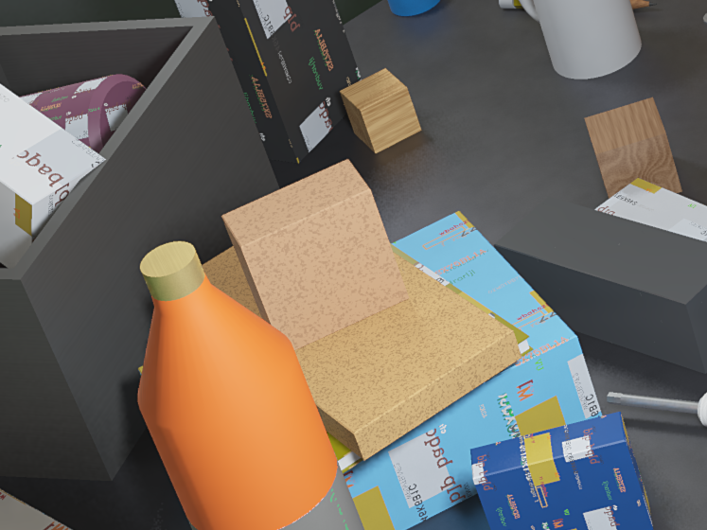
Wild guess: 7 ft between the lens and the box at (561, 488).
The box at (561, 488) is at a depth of 5 ft.
